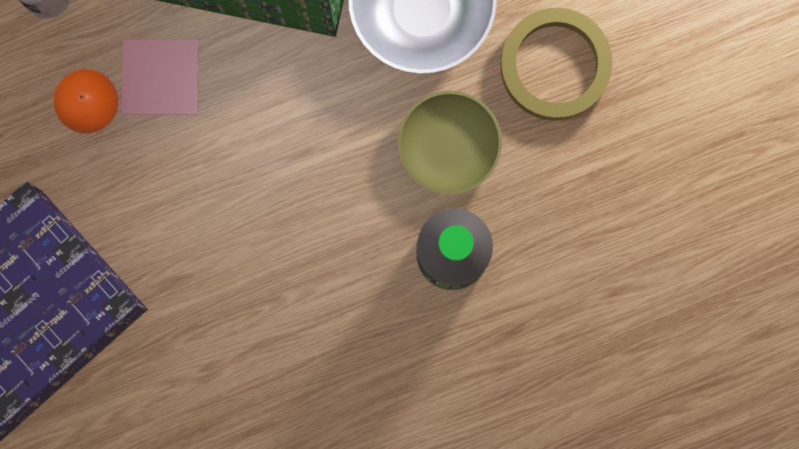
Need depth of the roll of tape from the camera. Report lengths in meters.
1.94 meters.
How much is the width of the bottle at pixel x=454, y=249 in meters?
0.07 meters.
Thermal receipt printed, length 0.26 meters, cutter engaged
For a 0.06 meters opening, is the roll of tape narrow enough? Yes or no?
No.
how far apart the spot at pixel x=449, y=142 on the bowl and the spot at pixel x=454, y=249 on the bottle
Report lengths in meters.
0.17 meters.
